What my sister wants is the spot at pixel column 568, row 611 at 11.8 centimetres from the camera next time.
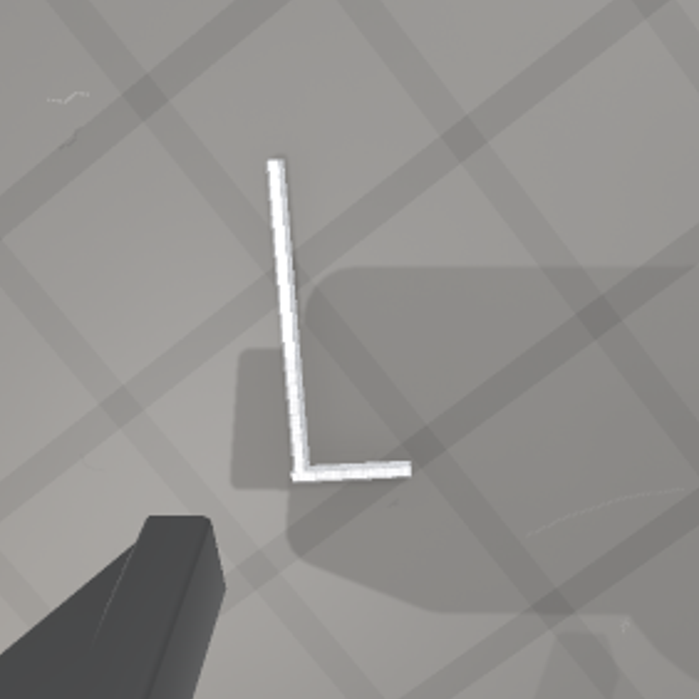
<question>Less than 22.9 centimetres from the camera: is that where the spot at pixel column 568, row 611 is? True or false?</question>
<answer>True</answer>
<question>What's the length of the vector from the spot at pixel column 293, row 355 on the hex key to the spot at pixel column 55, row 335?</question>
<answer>4.3 centimetres</answer>
